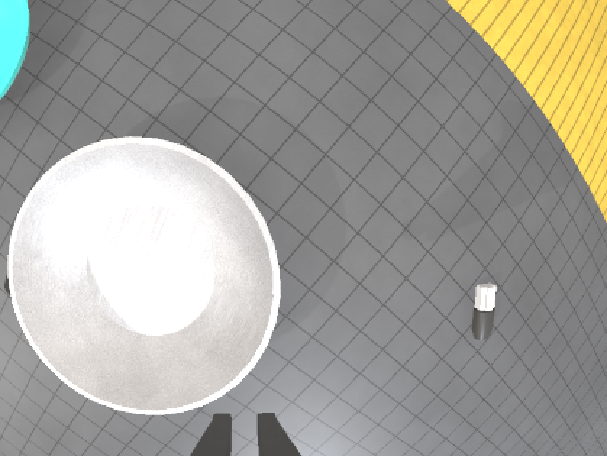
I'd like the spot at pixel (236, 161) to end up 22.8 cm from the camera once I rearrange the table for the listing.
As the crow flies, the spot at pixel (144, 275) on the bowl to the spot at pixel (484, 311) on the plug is 20.3 cm.
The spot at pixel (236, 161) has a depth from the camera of 18.7 cm.
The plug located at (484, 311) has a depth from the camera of 20.7 cm.
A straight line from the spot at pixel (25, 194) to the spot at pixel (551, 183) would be 33.8 cm long.
